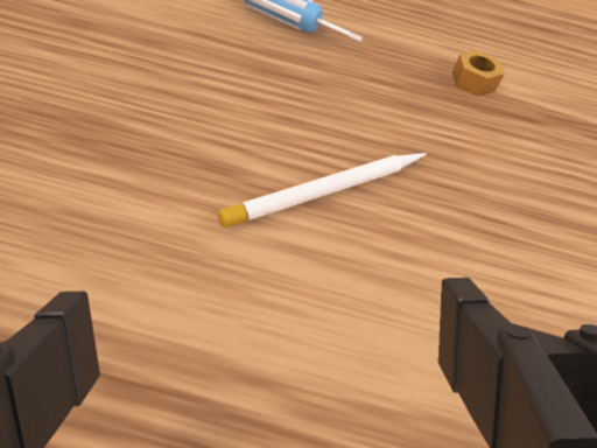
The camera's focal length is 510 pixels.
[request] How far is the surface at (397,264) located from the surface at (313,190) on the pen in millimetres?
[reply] roughly 63mm
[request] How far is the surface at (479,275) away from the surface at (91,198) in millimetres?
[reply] roughly 217mm
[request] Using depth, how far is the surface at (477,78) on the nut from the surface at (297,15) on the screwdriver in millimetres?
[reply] roughly 145mm
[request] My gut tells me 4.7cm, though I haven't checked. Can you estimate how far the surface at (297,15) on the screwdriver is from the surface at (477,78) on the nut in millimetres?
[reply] roughly 145mm
